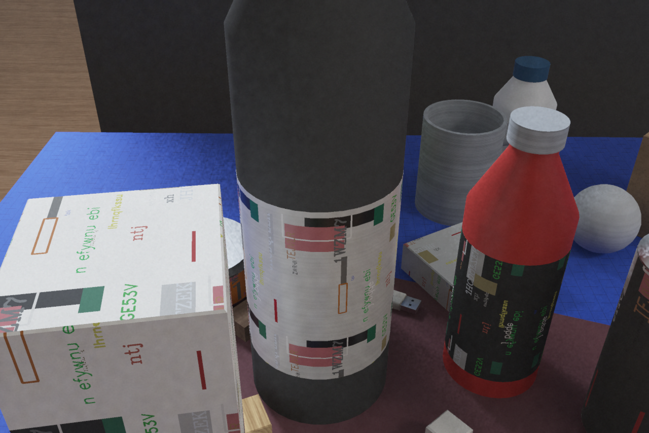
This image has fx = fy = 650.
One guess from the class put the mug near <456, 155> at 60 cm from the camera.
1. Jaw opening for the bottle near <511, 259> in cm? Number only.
6
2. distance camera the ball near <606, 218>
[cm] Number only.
50.4
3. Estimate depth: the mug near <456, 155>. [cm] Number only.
53.3
